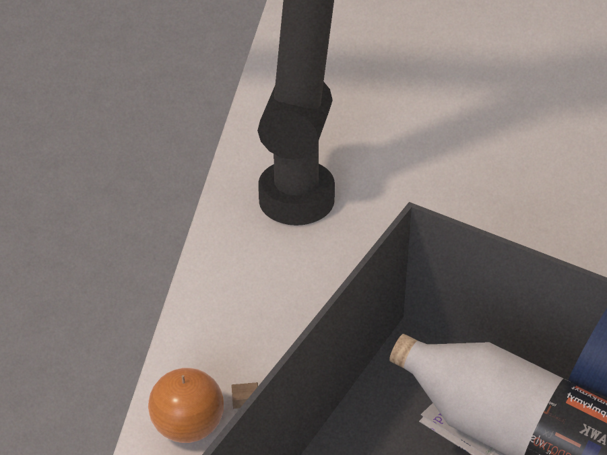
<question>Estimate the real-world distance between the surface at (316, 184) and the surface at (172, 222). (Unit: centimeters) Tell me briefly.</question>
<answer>Straight line: 137.6 centimeters.</answer>
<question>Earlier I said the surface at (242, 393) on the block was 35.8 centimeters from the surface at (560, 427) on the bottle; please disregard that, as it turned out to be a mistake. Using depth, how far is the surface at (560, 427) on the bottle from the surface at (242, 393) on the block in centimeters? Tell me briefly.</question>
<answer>~35.4 centimeters</answer>
